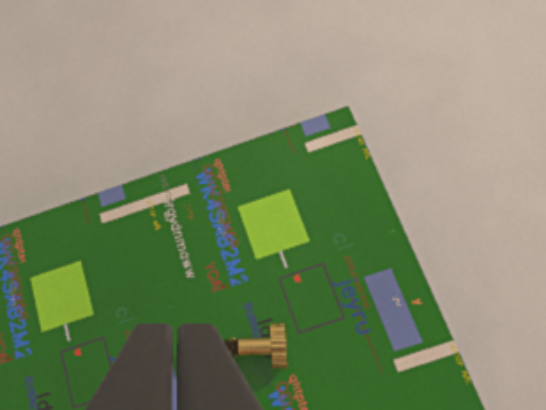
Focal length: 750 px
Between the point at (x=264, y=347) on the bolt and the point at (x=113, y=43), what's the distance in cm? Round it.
~15 centimeters
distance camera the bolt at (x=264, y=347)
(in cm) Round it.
~25 centimeters
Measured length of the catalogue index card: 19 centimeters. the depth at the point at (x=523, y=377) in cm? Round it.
~27 centimeters
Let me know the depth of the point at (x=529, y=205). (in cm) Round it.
~29 centimeters
